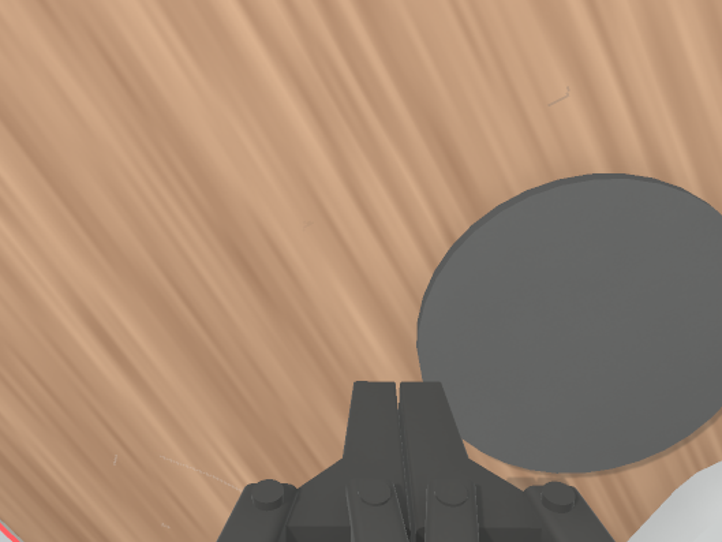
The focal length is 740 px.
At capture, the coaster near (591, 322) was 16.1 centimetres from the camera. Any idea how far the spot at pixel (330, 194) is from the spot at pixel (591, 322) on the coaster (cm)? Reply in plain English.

6.3 cm

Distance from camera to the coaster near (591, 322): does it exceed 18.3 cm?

No

